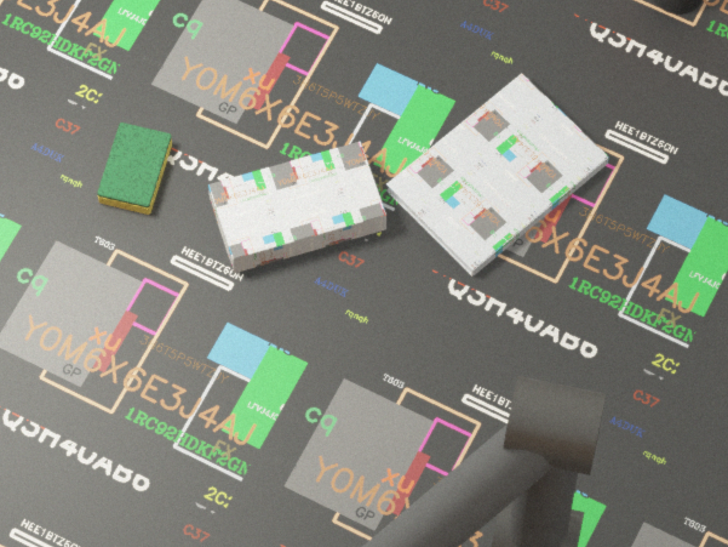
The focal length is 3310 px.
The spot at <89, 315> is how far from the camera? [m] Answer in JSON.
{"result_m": 3.6}
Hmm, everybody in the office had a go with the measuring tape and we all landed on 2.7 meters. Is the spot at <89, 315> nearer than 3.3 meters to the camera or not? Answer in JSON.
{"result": true}
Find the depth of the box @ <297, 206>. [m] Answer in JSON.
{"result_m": 2.7}
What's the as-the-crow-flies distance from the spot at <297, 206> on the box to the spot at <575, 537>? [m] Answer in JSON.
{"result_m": 0.4}
